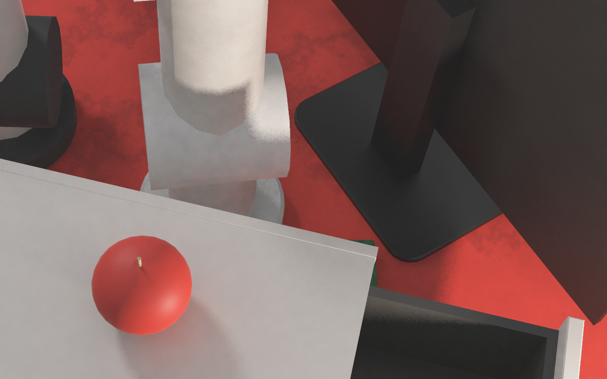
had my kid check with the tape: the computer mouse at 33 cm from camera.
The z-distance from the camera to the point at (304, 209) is 111.1 cm.
